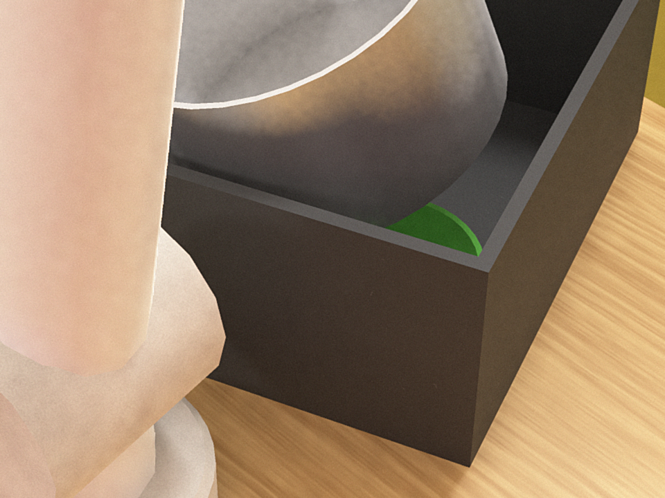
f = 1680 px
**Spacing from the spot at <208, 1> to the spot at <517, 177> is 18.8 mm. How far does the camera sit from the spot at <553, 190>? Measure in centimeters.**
74cm

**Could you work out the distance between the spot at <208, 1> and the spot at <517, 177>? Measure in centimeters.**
18.8 mm can't be right. It looks like about 18.8cm.

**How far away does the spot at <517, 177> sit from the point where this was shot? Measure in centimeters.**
88.7cm

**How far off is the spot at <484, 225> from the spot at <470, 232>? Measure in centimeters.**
4.9cm

